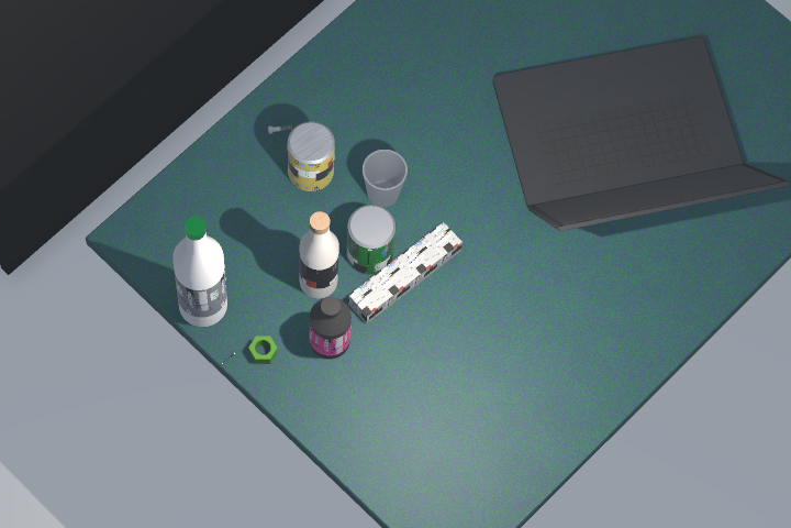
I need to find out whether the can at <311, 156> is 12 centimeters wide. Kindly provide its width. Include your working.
Depth ≈ 352.5 cm
Opposite edges: (288, 156), (333, 156)
Size in the image = 333 - 288 = 45 px
Focal length ≈ 2260 px
Physical size = depth × size in the image / focal length = 352.5 × 45 / 2260 = 7.0 cm
